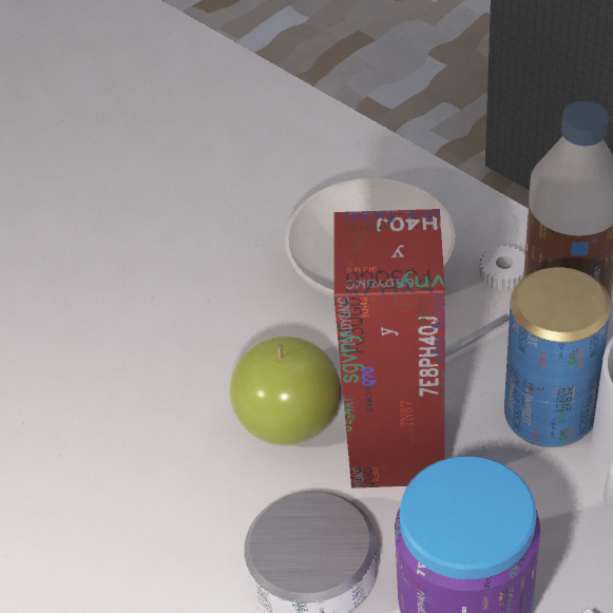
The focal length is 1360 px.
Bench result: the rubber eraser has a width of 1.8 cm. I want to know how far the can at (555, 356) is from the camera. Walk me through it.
Actual size ≈ 6.2 cm
Endpoints: (508, 354), (602, 360)
Size in pixels = √((602 − 508)² + (360 − 354)²) = 94 px
Depth = focal length × actual size / size in pixels = 1360 × 6.2 / 94 = 89.7 cm
